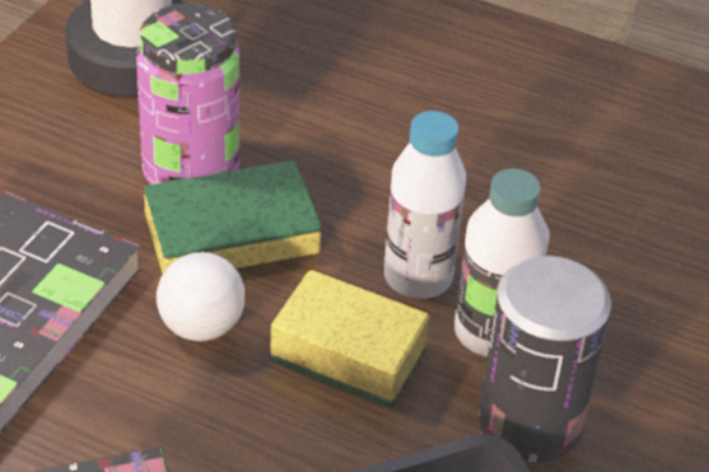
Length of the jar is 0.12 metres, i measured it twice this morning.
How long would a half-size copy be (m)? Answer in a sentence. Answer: Going by the figure you gave, it's 0.06 metres.
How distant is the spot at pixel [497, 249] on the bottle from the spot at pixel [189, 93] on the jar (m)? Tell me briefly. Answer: Straight line: 0.24 metres.
